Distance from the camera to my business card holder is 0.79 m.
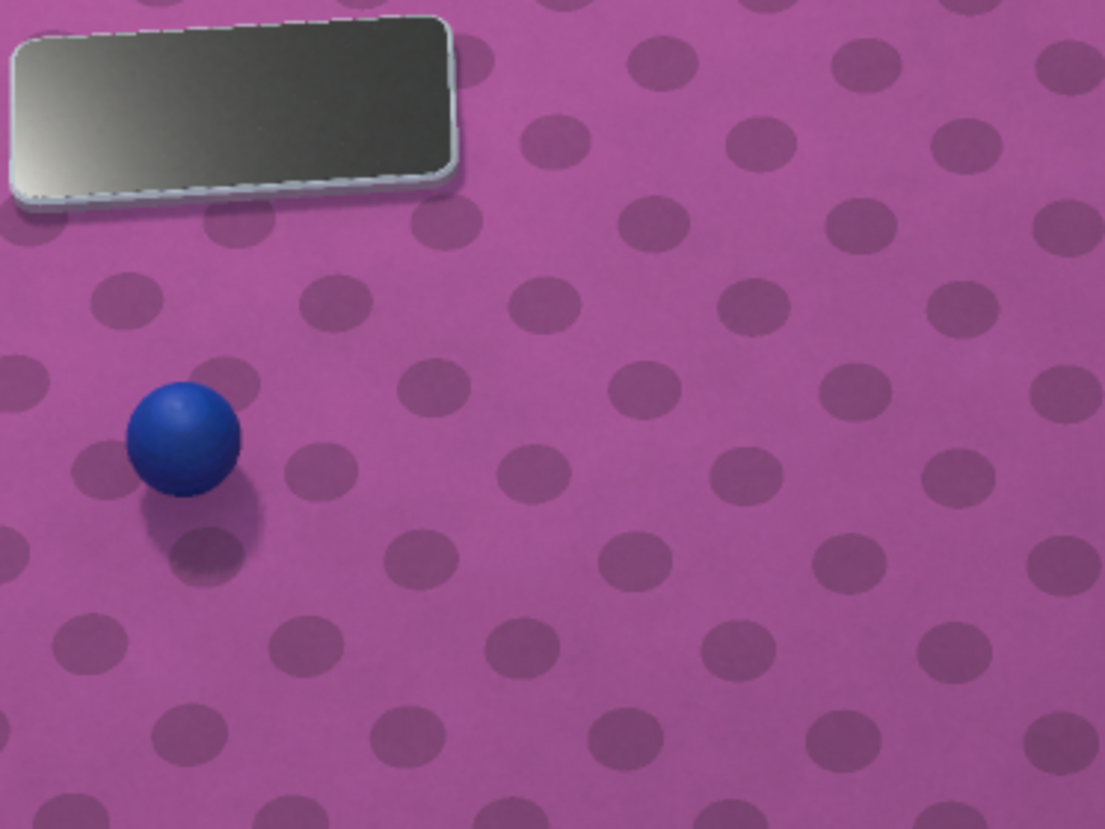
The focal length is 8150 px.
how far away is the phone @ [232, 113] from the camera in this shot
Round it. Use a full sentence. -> The phone @ [232, 113] has a depth from the camera of 2.9 m.
